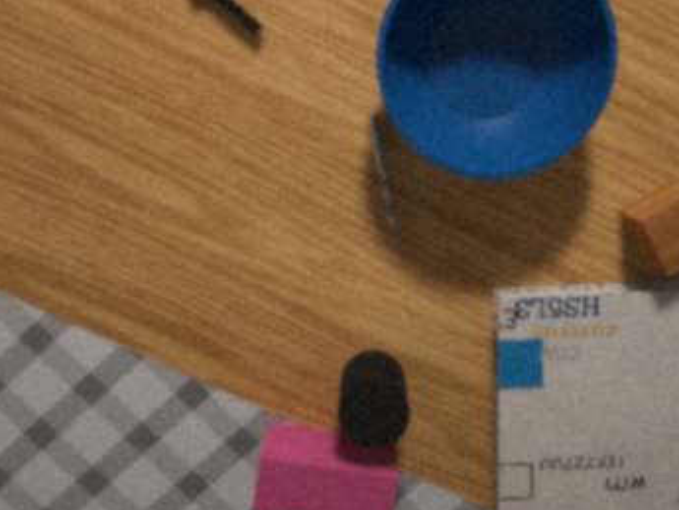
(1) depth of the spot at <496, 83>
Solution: About 33.5 centimeters.
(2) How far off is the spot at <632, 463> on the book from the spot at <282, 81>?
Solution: About 25.6 centimeters.
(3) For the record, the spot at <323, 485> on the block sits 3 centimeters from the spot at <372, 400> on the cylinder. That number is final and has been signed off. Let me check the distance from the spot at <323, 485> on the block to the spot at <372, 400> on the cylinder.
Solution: 3 centimeters.
